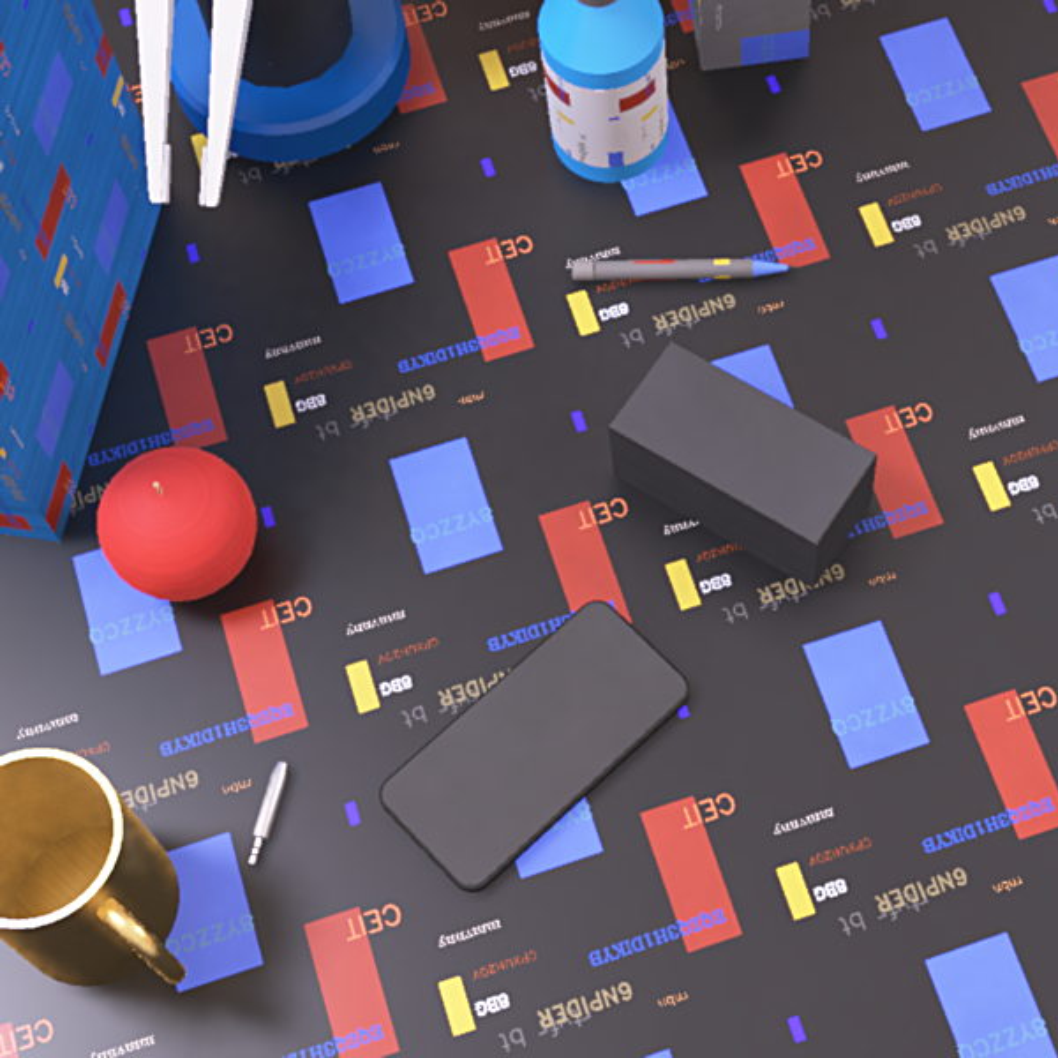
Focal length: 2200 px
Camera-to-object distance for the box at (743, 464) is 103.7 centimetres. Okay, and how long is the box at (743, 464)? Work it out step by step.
Distance from the camera: about 103.7 cm (your figure)
Endpoints: (630, 399), (854, 526)
Apparent size = sqrt((854 - 630)^2 + (526 - 399)^2) = 257 px
Real size = distance from the camera * apparent size / focal length = 103.7 * 257 / 2200 = 12.1 cm
